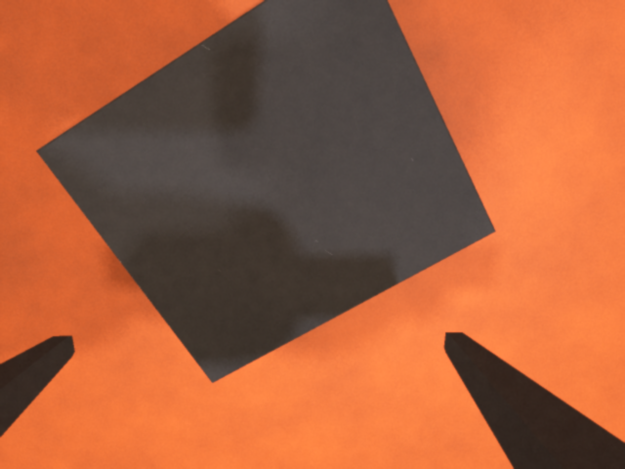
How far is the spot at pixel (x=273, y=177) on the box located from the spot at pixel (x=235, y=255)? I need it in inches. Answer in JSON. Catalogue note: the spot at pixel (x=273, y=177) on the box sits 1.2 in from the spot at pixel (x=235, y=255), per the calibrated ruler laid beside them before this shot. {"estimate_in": 1.2}
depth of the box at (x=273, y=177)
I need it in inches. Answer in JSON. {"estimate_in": 5}
